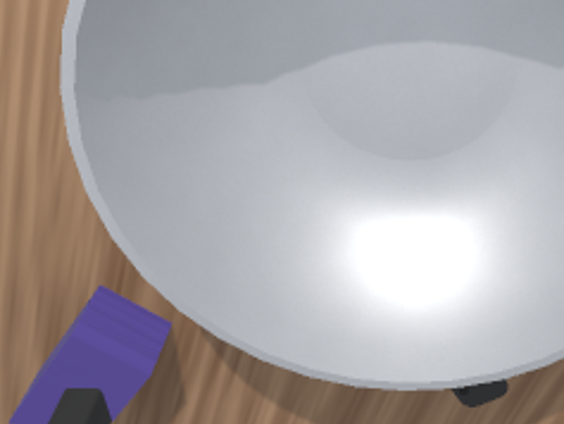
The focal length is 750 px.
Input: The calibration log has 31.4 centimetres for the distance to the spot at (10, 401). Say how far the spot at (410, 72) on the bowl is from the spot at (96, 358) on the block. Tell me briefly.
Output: It comes to 13.8 centimetres.
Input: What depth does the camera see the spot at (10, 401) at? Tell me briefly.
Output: Using the given value, 31.4 centimetres.
